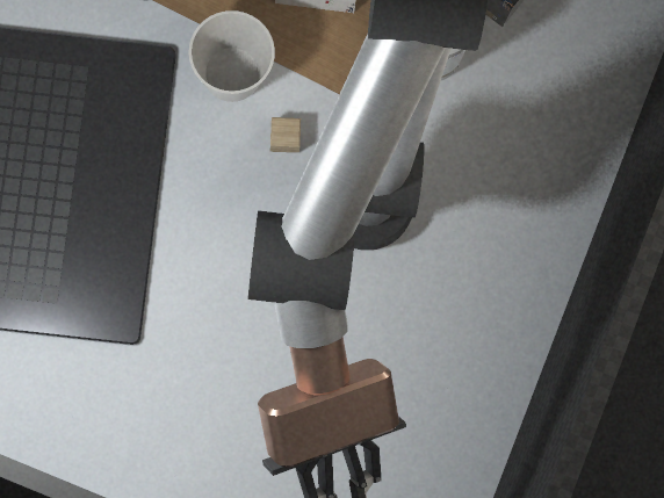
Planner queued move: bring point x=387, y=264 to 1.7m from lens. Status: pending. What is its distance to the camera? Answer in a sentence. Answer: Relative to the camera, point x=387, y=264 sits at a depth of 1.94m.
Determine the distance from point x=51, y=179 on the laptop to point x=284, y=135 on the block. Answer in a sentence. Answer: The direct distance between point x=51, y=179 on the laptop and point x=284, y=135 on the block works out to 0.26m.
